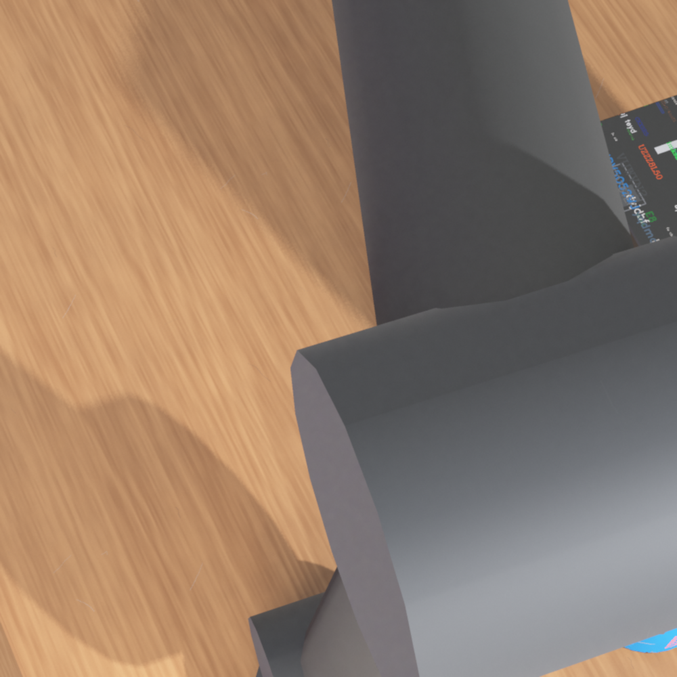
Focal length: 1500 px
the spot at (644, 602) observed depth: 290 millimeters
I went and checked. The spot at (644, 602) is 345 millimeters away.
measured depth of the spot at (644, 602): 345 millimeters
